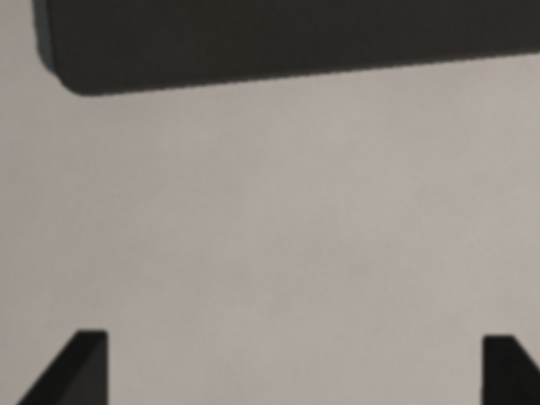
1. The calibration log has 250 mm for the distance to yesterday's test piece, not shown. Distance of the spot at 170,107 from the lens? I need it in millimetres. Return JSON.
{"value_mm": 269}
